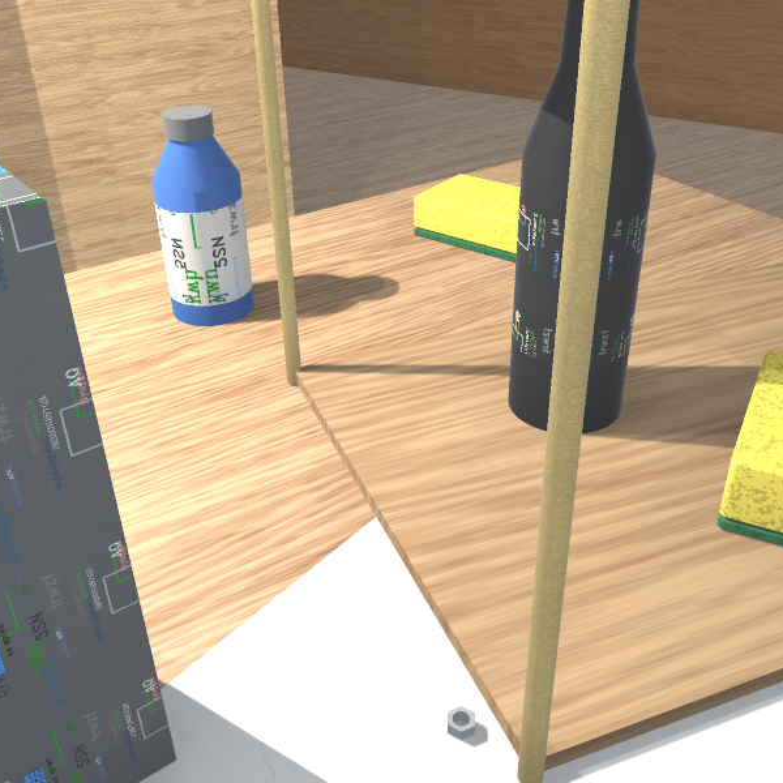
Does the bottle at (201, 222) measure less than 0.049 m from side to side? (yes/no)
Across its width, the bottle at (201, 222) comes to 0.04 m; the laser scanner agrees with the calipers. Yes.
